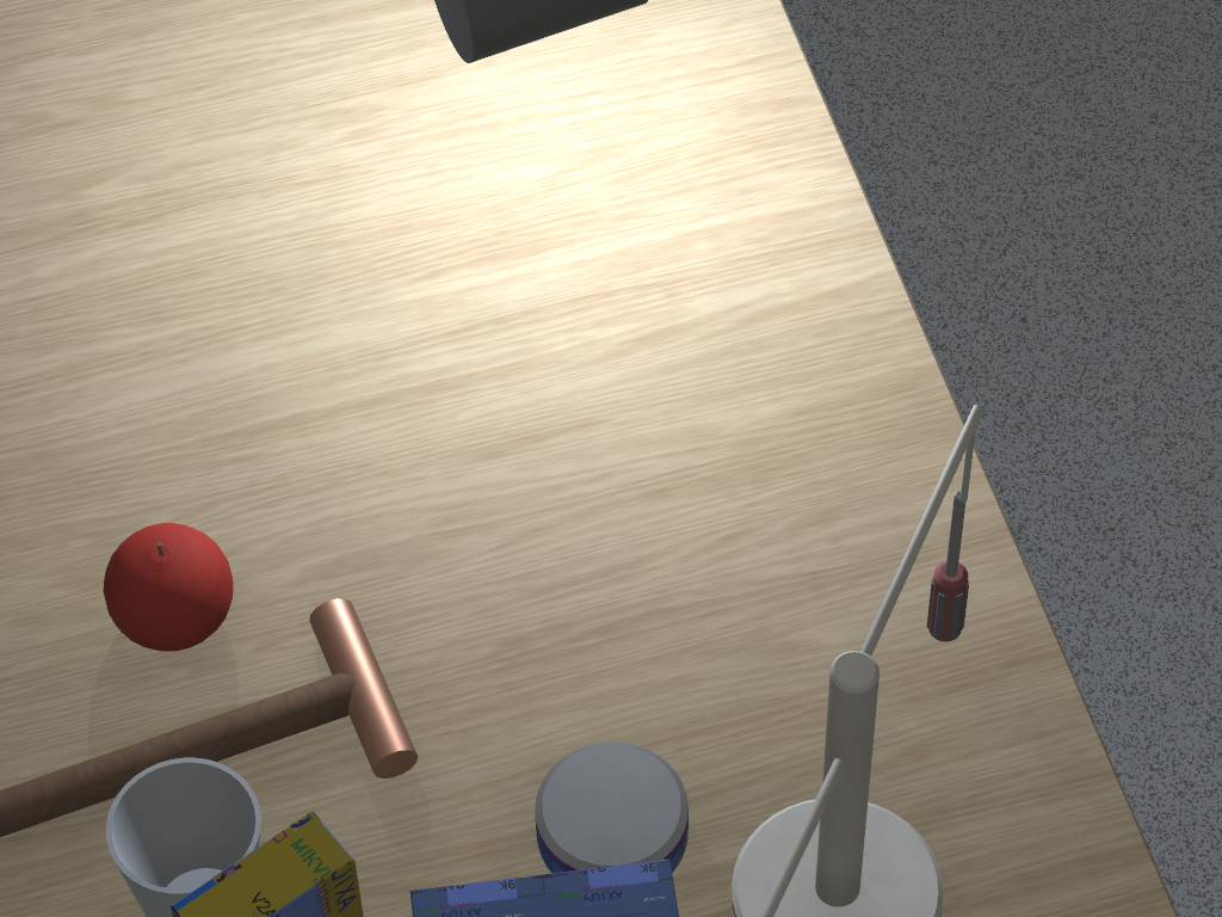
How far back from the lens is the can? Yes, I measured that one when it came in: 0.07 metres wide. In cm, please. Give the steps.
Actual span = 7.0 cm (your figure)
Edge pixels: (535, 807), (687, 807)
Apparent span = 687 - 535 = 152 px
Focal length ~ 3490 px
Distance = focal length * actual span / apparent span = 3490 * 7.0 / 152 = 160.7 cm
